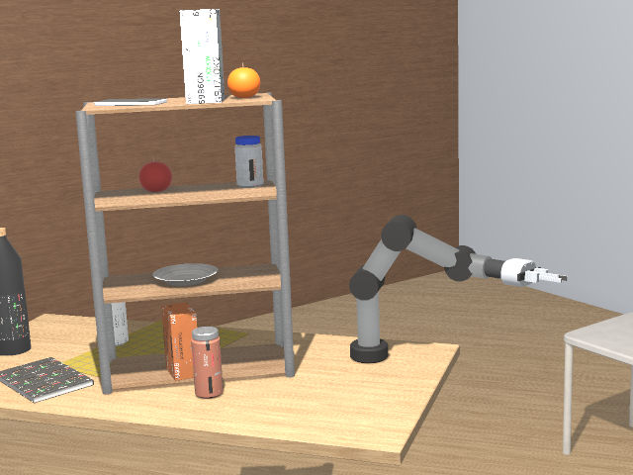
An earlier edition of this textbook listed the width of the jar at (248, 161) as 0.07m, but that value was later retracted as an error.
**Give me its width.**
0.06m

